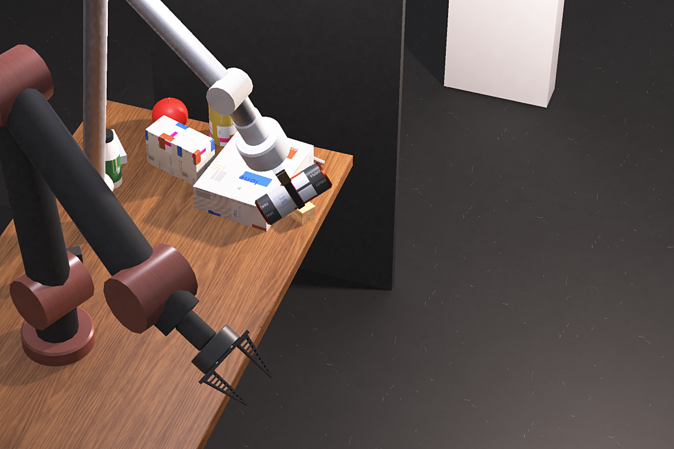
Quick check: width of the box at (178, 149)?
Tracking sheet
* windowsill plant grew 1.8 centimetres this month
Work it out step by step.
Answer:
Distance ≈ 362.2 cm
Endpoints: (145, 133), (209, 165)
Size in pixels = √((209 - 145)² + (165 - 133)²) = 72 px
Focal length ≈ 1810 px
Physical size = distance · size in pixels / focal length = 362.2 · 72 / 1810 = 14.4 cm
